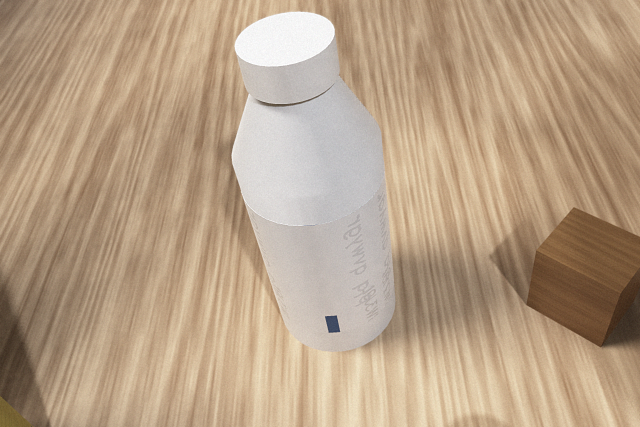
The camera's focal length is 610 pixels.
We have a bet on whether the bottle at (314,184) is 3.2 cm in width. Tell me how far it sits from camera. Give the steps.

Actual span ≈ 4.9 cm
Opposite edges: (240, 188), (384, 175)
Span in pixels = √((384 − 240)² + (188 − 175)²) = 145 px
Distance from the camera = focal length × actual span / span in pixels = 610 × 4.9 / 145 = 20.6 cm
